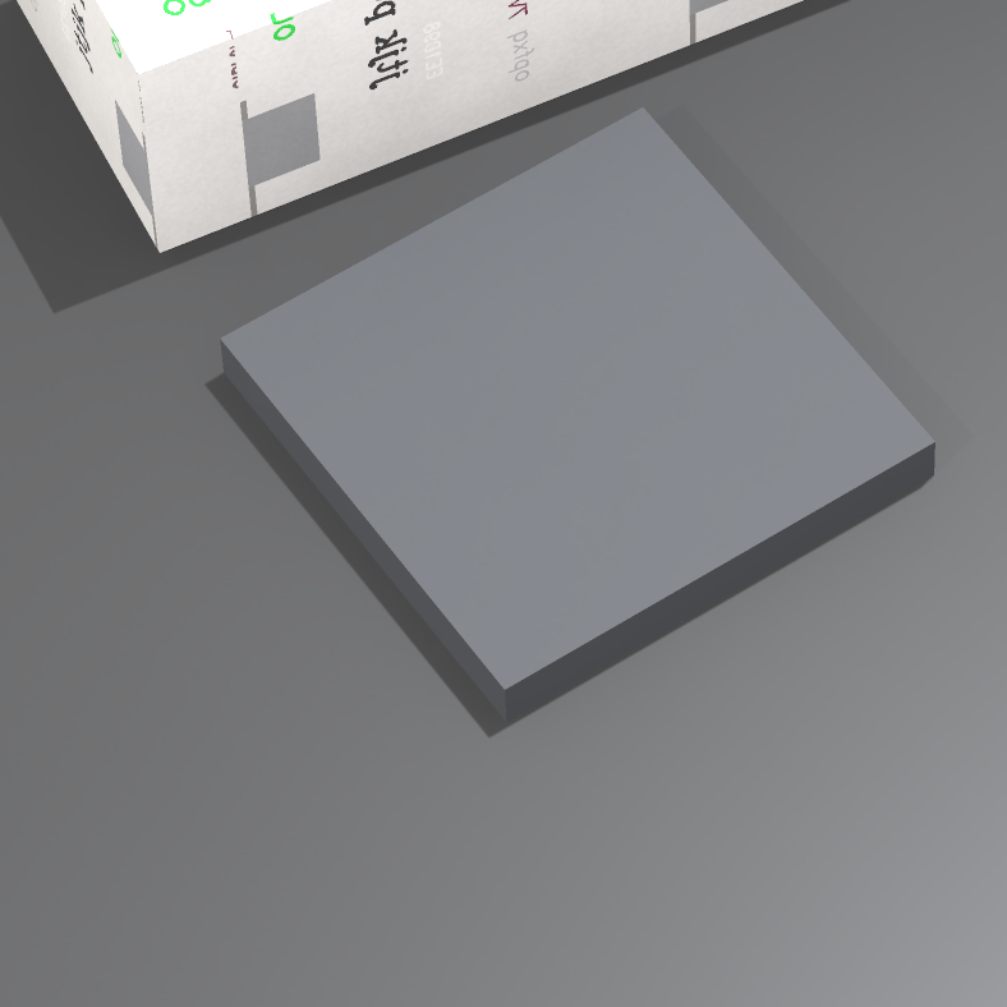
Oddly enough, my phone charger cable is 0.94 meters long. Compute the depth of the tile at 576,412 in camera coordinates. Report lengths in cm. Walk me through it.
Real span: about 6.6 cm
Edges: (355, 535), (794, 281)
Span in pixels = sqrt((794 - 355)^2 + (535 - 281)^2) = 507 px
Focal length: about 6930 px
Depth = focal length * real span / span in pixels = 6930 * 6.6 / 507 = 90.2 cm
